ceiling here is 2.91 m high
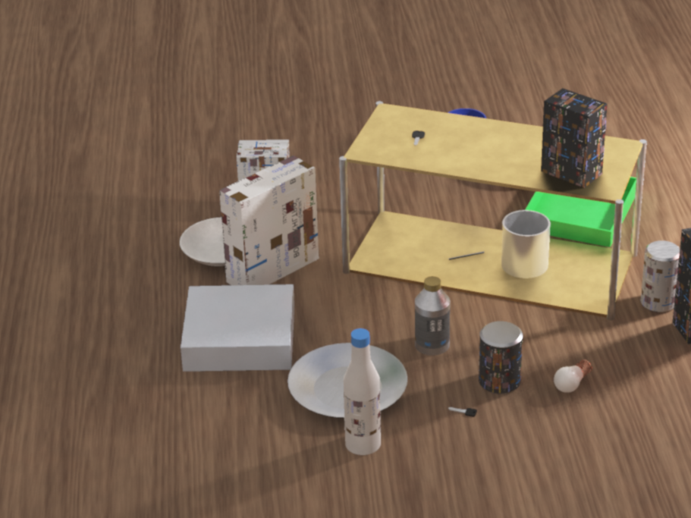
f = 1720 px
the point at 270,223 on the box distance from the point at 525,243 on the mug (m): 0.48
